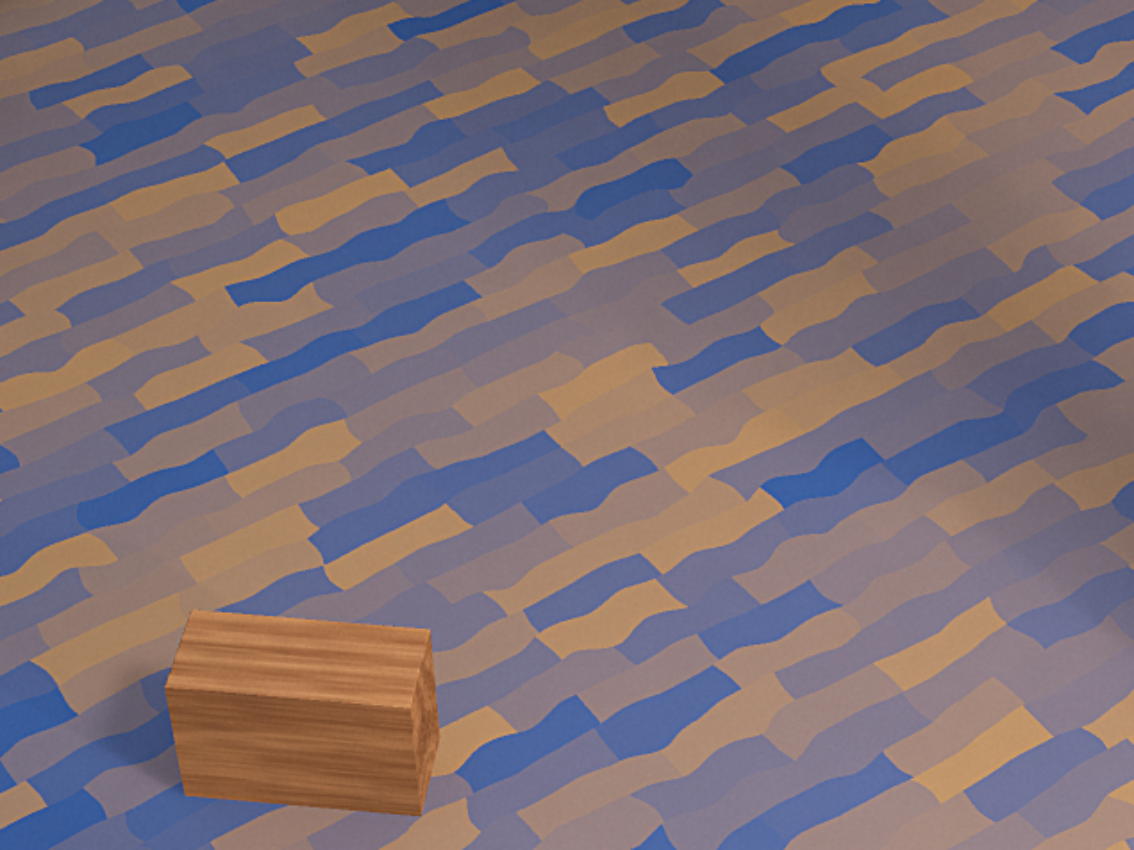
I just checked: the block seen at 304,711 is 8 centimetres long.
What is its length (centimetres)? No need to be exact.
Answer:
The span of the block seen at 304,711 along its longest direction is 8 centimetres.
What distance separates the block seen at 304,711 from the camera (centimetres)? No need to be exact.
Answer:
Measured from the camera, the block seen at 304,711 is 79 centimetres away.
